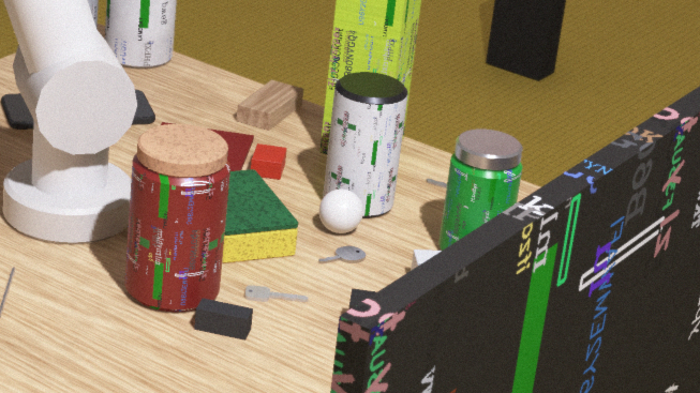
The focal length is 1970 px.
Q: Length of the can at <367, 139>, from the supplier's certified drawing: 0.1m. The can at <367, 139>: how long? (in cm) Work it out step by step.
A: Actual size ~ 10.0 cm (given)
Answer: 10.0 cm
